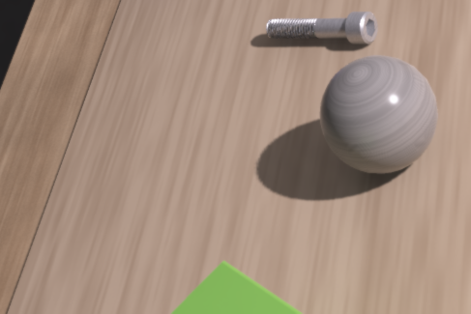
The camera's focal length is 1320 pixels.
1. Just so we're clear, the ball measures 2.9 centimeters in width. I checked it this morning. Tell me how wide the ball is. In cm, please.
It's 2.9 centimeters, as stated.
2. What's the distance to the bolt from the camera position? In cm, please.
Depth: 38.5 centimeters.
